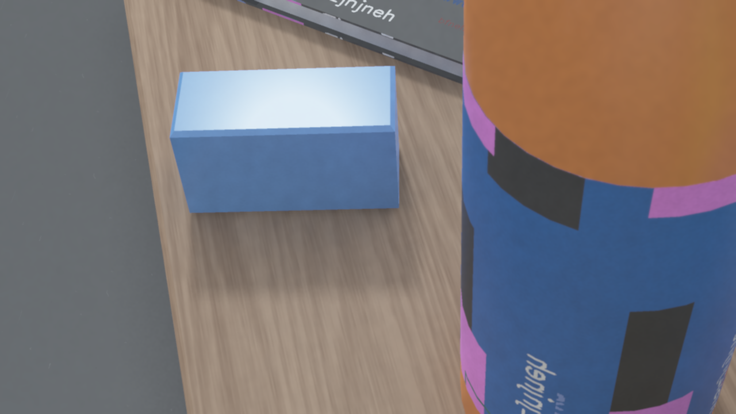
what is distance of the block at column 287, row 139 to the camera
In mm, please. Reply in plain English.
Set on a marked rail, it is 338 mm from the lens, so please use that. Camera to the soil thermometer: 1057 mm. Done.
The depth is 338 mm.

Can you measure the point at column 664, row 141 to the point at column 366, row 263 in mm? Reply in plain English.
I get 162 mm.

